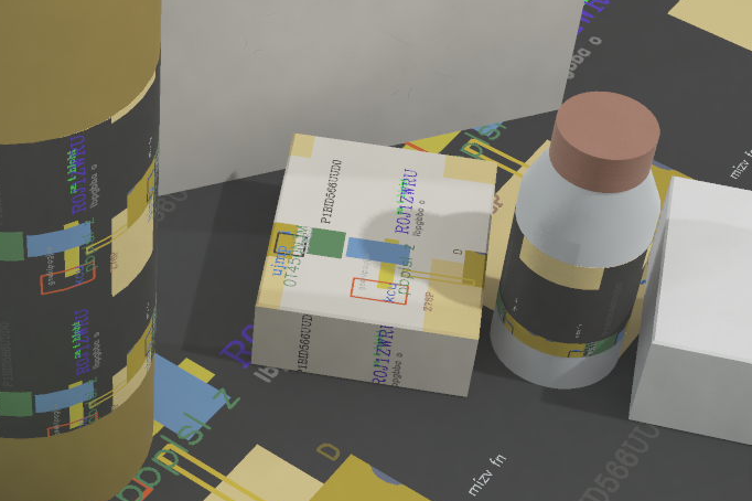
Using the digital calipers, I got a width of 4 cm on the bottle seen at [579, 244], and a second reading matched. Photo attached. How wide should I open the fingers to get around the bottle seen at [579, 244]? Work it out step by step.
Actual size = 4.0 cm (as stated)
There's nothing to calculate: the width is 4.0 cm.
